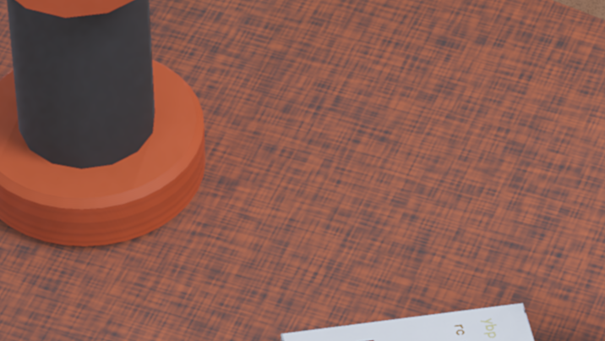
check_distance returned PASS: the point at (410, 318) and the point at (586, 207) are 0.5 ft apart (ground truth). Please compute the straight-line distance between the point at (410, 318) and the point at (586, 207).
0.5 ft

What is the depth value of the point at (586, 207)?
4.3 ft

